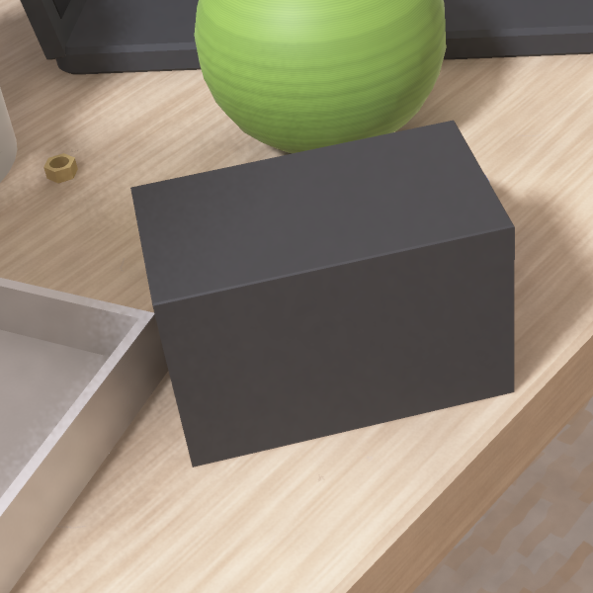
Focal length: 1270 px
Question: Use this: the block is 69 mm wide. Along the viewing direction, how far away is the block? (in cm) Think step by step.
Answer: Physical span = 6.9 cm (as stated)
Opposite edges: (158, 328), (514, 246)
Span in the image = sqrt((514 - 158)^2 + (328 - 246)^2) = 365 px
Distance from the camera = focal length * physical span / span in the image = 1270 * 6.9 / 365 = 24.0 cm
